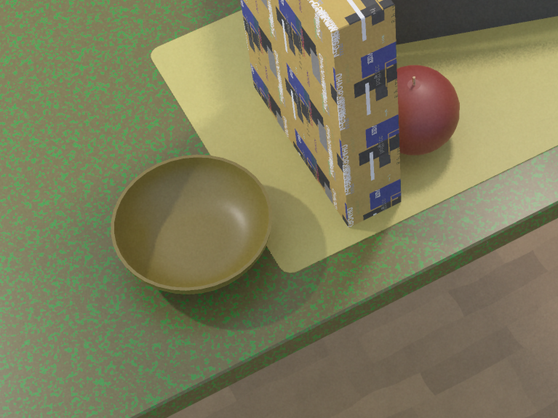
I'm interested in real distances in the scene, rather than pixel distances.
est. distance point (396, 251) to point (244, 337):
0.5 ft
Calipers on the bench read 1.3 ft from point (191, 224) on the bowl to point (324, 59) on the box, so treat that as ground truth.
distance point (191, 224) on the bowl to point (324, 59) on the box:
1.3 ft
